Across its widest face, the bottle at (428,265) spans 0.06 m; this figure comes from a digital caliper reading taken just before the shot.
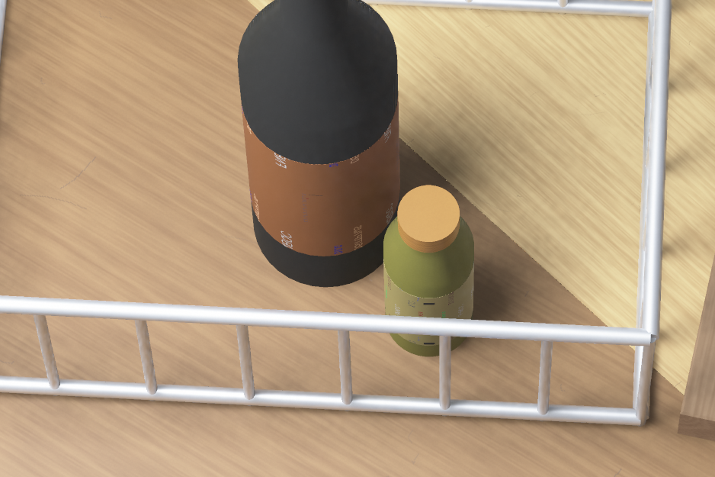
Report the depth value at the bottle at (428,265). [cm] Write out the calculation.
True size ≈ 6.0 cm (given)
Endpoints: (383, 252), (473, 252)
Size in pixels = 473 − 383 = 90 px
Focal length ≈ 4230 px
Depth = focal length × true size ÷ size in pixels = 4230 × 6.0 ÷ 90 = 282.0 cm
